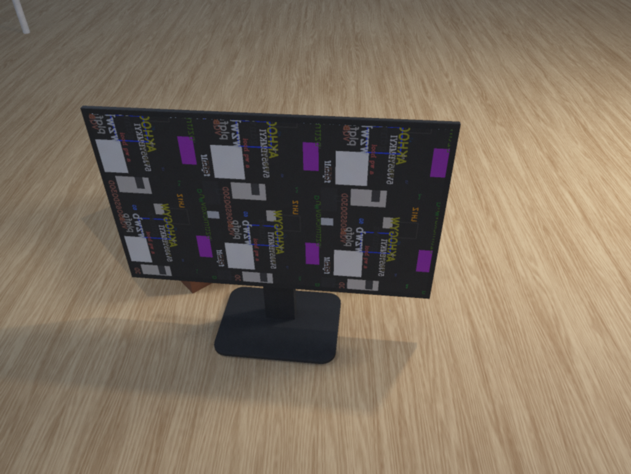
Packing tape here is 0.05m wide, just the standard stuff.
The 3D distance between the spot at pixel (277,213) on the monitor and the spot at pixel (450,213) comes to 0.58m.
